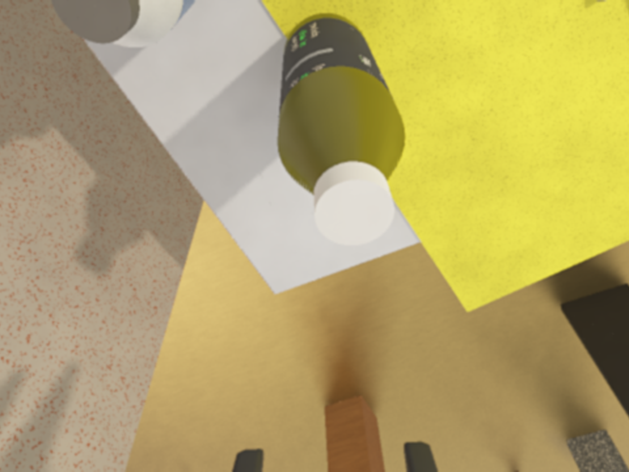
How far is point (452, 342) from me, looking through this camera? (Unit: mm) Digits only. 1834
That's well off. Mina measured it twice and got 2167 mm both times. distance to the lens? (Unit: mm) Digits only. 2167
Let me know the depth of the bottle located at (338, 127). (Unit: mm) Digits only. 210
